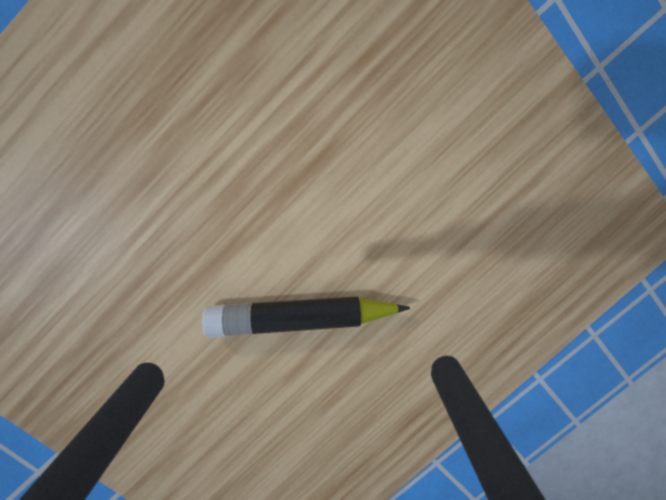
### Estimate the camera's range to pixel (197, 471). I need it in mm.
231 mm

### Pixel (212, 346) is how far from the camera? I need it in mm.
214 mm

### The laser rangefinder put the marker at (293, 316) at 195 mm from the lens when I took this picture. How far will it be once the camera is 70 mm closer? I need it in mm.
125 mm

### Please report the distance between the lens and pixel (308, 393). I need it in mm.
225 mm

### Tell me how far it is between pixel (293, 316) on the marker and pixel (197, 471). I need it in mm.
134 mm

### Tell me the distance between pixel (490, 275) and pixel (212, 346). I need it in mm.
179 mm

